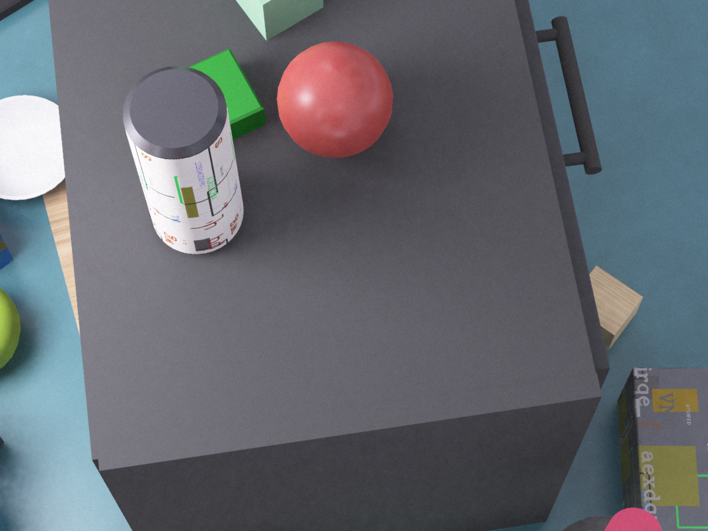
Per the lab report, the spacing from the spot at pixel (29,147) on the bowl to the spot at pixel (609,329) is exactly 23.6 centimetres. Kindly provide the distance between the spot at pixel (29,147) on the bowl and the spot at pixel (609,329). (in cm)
I get 23.6 centimeters.

